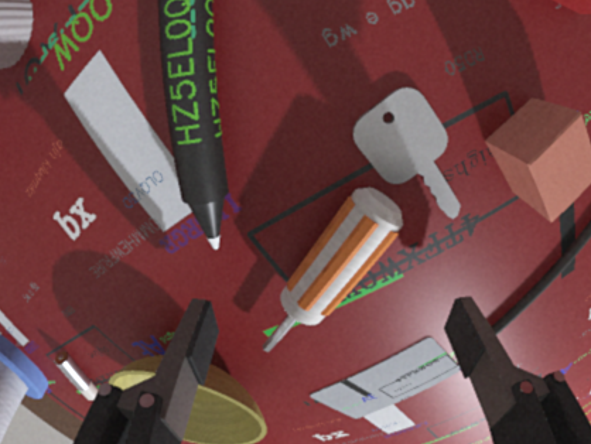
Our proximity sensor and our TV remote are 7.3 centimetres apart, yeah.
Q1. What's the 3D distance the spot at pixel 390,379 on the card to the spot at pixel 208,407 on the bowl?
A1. about 12.3 centimetres

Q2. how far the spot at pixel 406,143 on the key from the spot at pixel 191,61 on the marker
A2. about 7.1 centimetres

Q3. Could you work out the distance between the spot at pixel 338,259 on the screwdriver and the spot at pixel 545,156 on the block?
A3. about 7.3 centimetres

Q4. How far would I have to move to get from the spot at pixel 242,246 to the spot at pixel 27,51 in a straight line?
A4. about 13.1 centimetres

